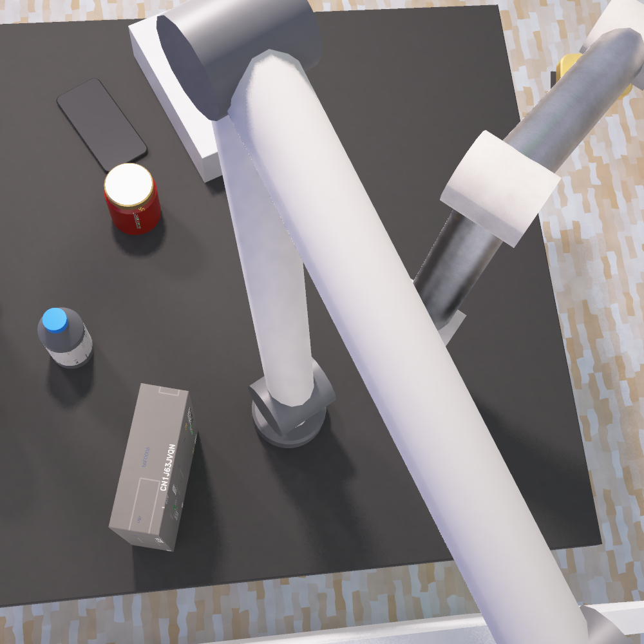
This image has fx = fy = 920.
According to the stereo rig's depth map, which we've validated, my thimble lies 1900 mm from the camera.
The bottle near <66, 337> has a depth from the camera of 1188 mm.
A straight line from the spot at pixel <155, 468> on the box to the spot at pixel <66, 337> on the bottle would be 257 mm long.
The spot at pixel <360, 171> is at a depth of 1414 mm.
